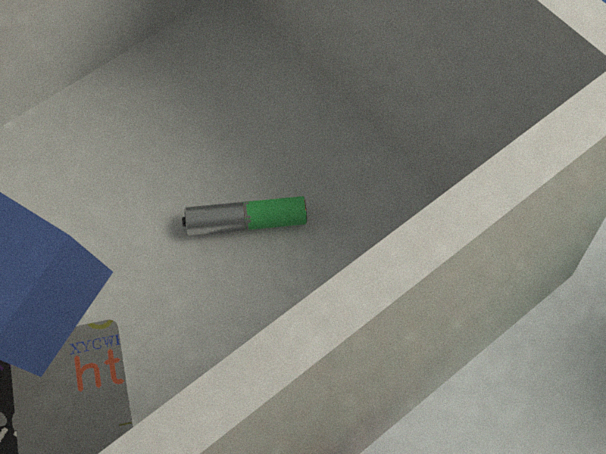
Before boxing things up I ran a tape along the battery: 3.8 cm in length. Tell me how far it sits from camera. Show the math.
Real size = 3.8 cm, as given
Opposite edges: (182, 221), (306, 210)
Apparent size = √((306 − 182)² + (221 − 210)²) = 124 px
Focal length ≈ 980 px
Depth = focal length × real size / apparent size = 980 × 3.8 / 124 = 30.0 cm
